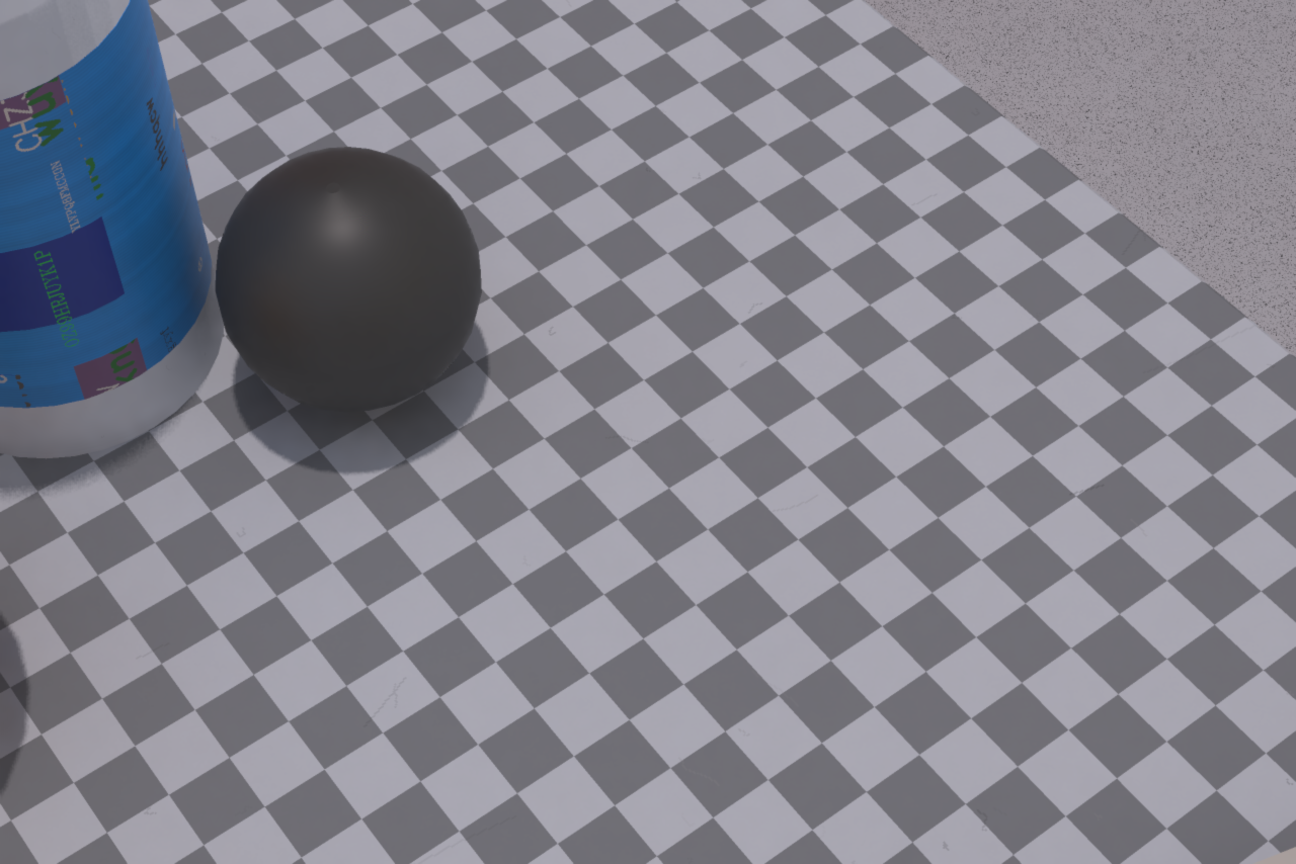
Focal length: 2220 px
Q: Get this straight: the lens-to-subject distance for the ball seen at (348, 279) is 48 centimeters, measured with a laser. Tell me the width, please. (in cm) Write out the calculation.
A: Depth = 48.0 cm (as stated)
Endpoints: (238, 352), (458, 206)
Apparent size = sqrt((458 - 238)^2 + (352 - 206)^2) = 264 px
Actual size = depth * apparent size / focal length = 48.0 * 264 / 2220 = 5.7 cm
